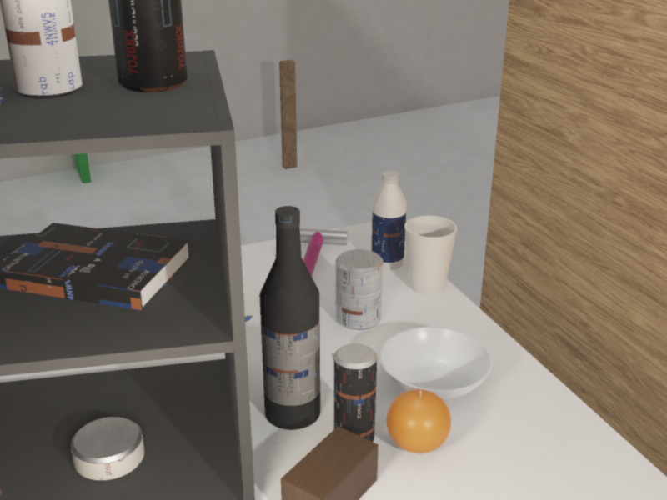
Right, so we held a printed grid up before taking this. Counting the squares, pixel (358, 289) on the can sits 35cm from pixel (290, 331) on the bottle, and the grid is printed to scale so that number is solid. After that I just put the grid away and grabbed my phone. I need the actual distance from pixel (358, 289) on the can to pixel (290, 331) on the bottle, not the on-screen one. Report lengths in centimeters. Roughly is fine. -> 35cm.
